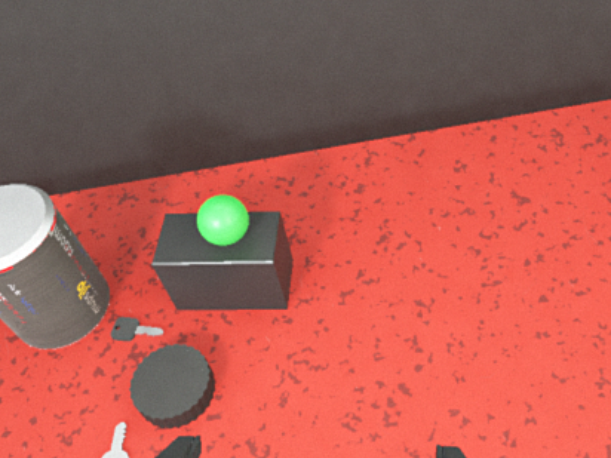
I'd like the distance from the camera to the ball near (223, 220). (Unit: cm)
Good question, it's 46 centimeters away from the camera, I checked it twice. 46
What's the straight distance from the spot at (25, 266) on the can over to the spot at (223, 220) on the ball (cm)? 13
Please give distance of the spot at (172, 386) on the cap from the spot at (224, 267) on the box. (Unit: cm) 9
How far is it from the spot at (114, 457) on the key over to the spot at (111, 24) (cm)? 39.8
